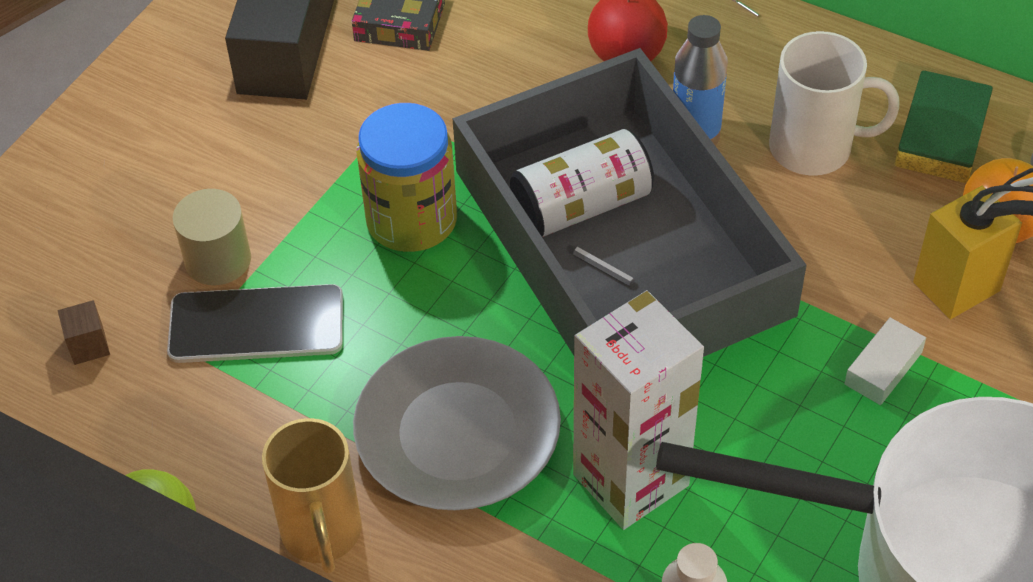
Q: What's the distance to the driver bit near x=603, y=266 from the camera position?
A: About 1.63 m from the camera.
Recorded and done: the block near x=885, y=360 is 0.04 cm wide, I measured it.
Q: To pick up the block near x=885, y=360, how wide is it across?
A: Roughly 0.04 m. The 0.04 cm figure must have the wrong number or unit.
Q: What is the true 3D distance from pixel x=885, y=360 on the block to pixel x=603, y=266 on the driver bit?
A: About 0.27 m, straight-line.
